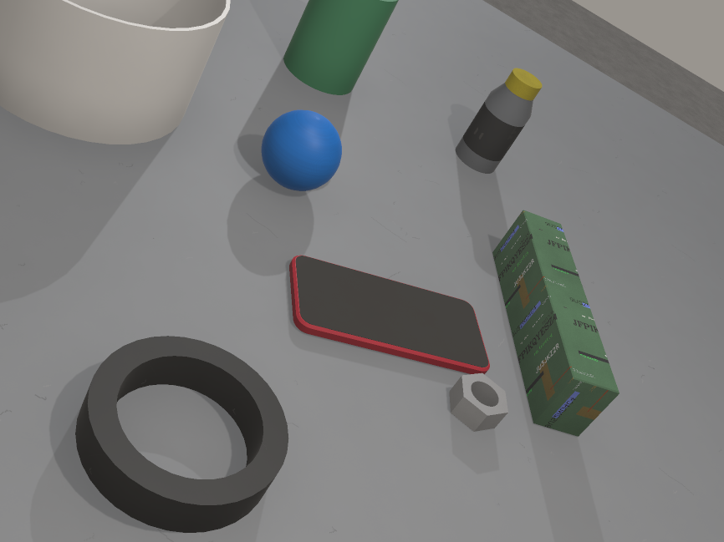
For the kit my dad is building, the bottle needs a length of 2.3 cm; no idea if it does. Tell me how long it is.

9.9 cm

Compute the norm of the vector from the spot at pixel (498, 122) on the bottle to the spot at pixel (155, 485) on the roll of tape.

50.3 cm

